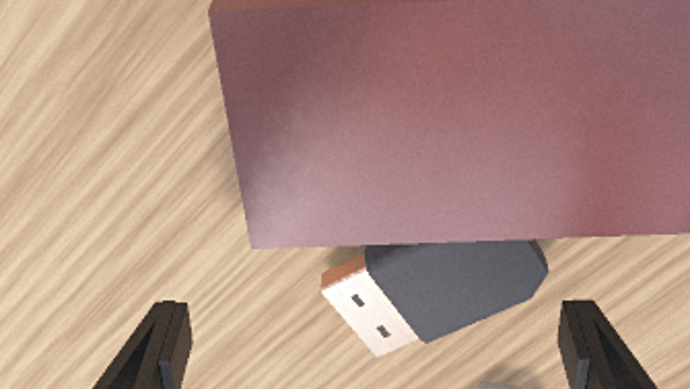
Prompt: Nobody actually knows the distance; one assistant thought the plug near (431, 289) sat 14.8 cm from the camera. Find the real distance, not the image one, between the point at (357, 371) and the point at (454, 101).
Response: about 9.7 cm

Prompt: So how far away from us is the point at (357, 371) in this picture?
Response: about 21.3 cm

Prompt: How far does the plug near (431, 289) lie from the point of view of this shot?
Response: about 18.5 cm

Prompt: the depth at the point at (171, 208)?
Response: about 18.9 cm

